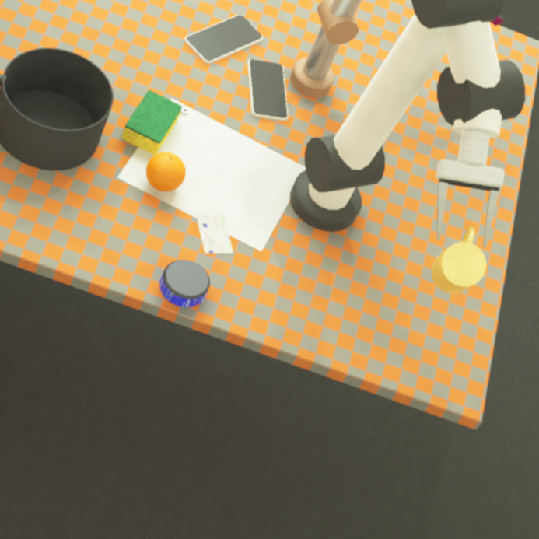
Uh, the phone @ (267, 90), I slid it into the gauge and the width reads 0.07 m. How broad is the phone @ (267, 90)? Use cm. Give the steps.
Real size ≈ 7.0 cm (your figure)
There's nothing to calculate: the width is 7.0 cm.
